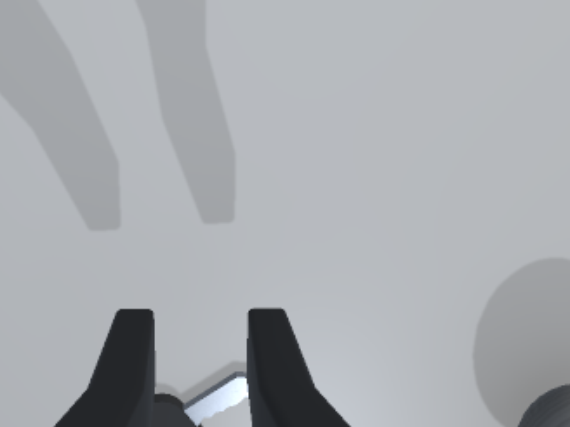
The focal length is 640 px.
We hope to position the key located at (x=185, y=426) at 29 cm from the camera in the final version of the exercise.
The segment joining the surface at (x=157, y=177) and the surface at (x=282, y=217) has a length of 3.4 cm.
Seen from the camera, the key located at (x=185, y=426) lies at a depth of 18.1 cm.
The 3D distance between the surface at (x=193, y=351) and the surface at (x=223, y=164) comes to 5.4 cm.
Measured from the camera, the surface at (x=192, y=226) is 16.3 cm away.
